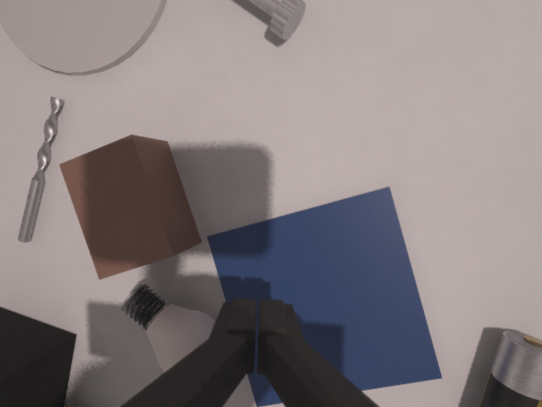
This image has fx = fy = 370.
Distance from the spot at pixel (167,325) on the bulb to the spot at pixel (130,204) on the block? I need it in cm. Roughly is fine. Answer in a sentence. Measured point to point, the spot at pixel (130,204) on the block and the spot at pixel (167,325) on the bulb are 5 centimeters apart.
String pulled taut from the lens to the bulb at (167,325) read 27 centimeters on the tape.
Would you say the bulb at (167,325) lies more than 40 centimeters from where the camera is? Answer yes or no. No
